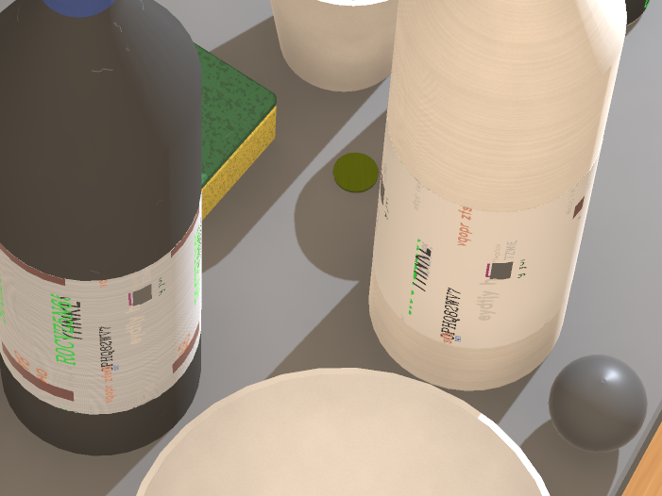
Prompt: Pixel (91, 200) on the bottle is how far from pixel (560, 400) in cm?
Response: ~26.8 cm

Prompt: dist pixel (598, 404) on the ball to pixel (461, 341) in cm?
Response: ~6.4 cm

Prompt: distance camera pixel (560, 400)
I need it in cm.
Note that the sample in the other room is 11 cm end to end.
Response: ~132.4 cm

